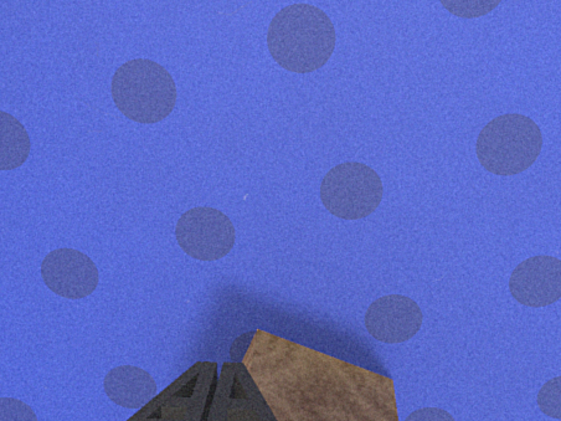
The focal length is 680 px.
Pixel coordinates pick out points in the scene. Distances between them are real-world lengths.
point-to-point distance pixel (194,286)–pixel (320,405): 6 centimetres.
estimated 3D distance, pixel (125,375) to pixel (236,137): 10 centimetres.
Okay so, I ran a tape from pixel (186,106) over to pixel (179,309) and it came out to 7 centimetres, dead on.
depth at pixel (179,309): 23 centimetres.
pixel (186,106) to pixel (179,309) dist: 7 centimetres.
